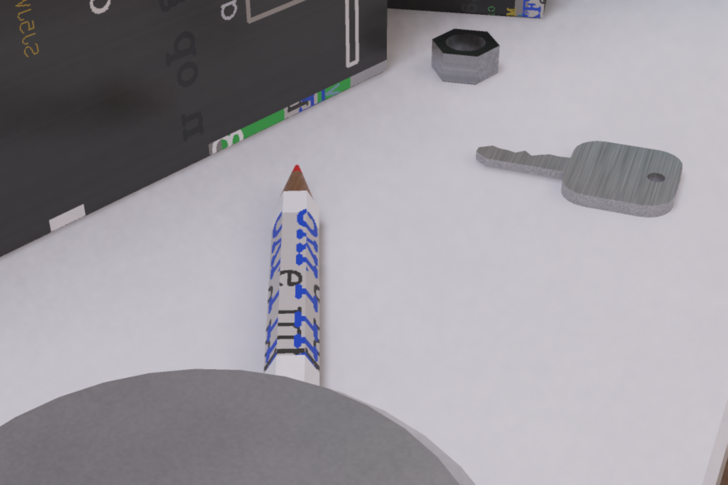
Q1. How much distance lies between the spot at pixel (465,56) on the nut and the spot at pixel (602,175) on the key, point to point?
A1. Approx. 59 mm.

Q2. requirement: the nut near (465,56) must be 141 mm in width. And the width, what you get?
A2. Approx. 18 mm.

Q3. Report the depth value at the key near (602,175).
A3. Approx. 268 mm.

